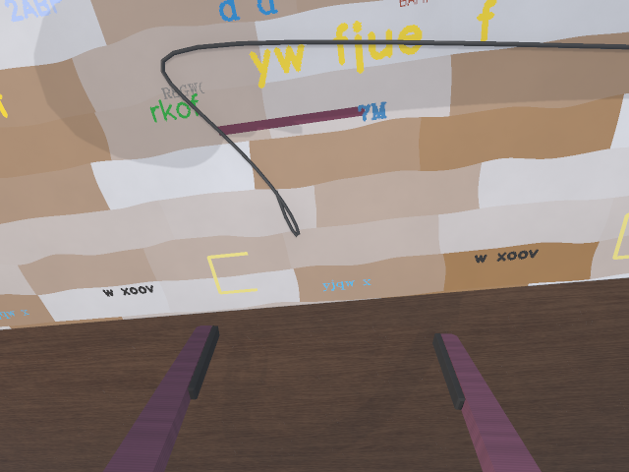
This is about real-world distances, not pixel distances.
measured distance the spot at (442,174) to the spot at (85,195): 33 centimetres
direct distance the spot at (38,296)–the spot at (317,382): 123 centimetres
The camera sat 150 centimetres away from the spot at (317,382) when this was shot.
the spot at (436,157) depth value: 31 centimetres
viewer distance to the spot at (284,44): 27 centimetres
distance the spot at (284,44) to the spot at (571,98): 23 centimetres
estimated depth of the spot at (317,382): 150 centimetres
